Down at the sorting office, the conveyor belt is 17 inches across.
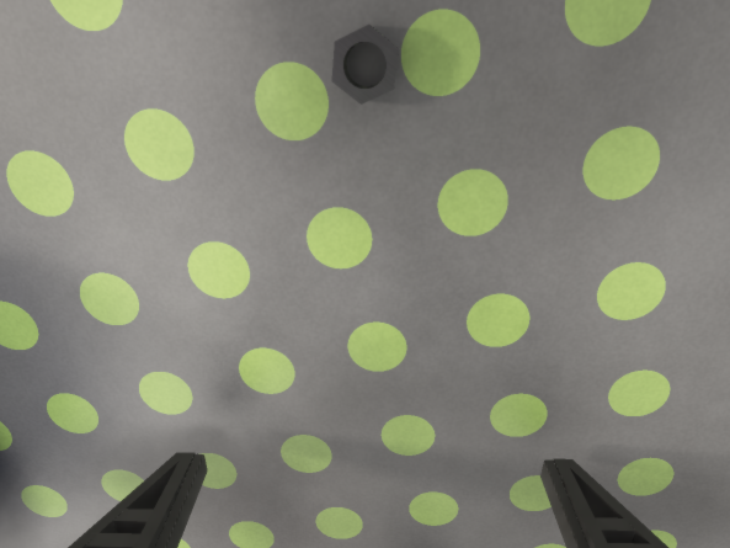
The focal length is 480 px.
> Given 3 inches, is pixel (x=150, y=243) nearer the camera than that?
No.
